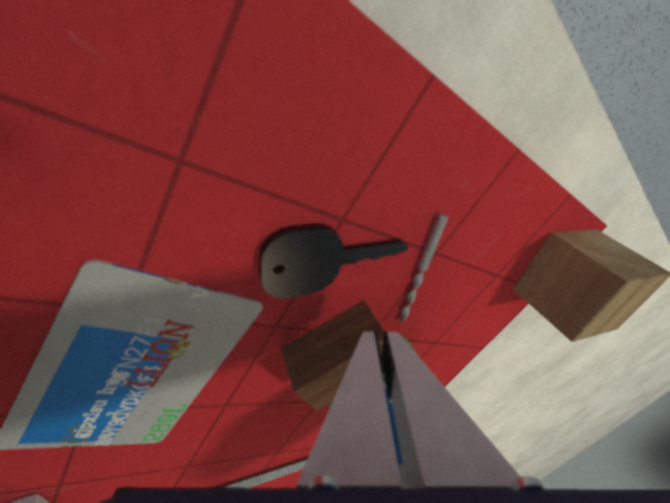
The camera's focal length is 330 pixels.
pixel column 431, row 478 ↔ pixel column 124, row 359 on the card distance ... 9.8 centimeters
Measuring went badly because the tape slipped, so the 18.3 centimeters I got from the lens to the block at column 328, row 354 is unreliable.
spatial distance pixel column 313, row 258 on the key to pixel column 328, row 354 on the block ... 4.2 centimeters
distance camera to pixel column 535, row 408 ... 38.7 centimeters
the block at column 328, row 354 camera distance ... 12.8 centimeters
